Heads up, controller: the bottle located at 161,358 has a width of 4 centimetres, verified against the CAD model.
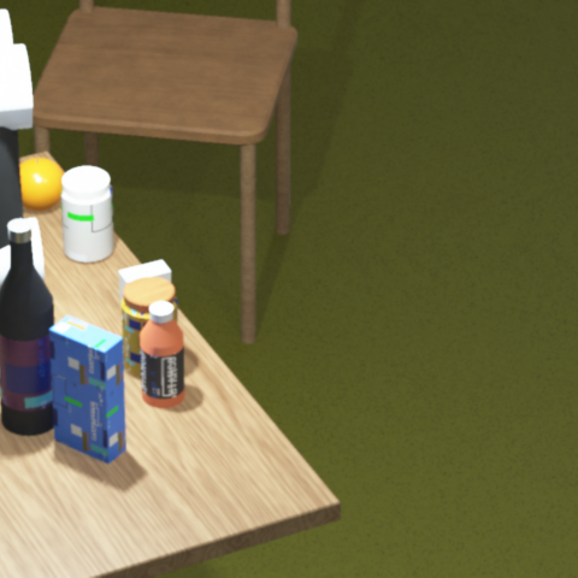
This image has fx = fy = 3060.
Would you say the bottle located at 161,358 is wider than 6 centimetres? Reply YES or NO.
NO
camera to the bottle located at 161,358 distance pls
289 centimetres
